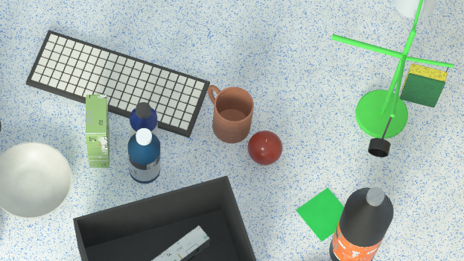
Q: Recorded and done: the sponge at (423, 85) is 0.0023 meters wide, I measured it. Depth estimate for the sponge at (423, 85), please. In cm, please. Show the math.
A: 0.0023 meters can't be right, so I'll go by the picture.
True size ≈ 7.2 cm
Opposite edges: (404, 80), (442, 90)
Apparent size = √((442 - 404)² + (90 - 80)²) = 39 px
Focal length ≈ 1310 px
Depth = focal length · true size / apparent size = 1310 · 7.2 / 39 = 241.8 cm
